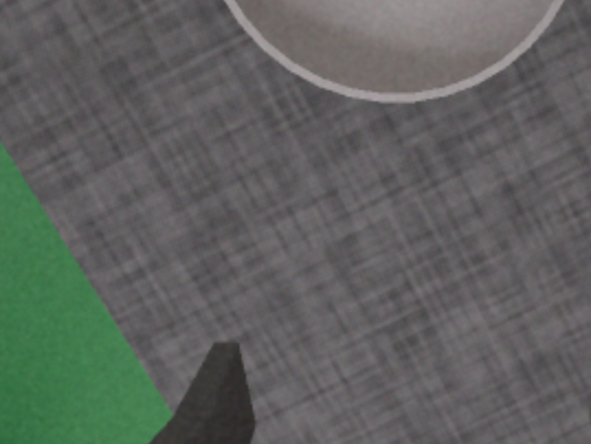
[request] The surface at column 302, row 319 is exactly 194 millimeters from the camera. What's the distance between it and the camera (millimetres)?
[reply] The distance between the lens and the surface at column 302, row 319 is 194 millimeters.
